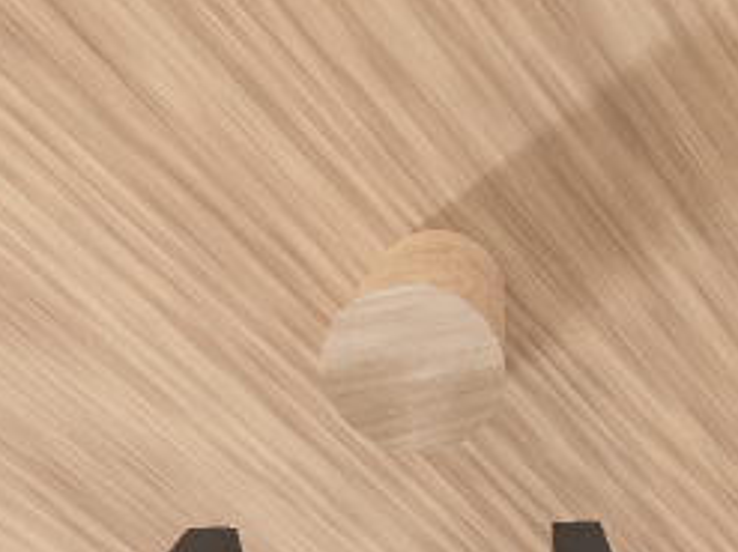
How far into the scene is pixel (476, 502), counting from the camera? About 6.4in.
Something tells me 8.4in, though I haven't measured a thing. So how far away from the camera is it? About 6.4in.
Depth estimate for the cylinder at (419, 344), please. About 4.2in.
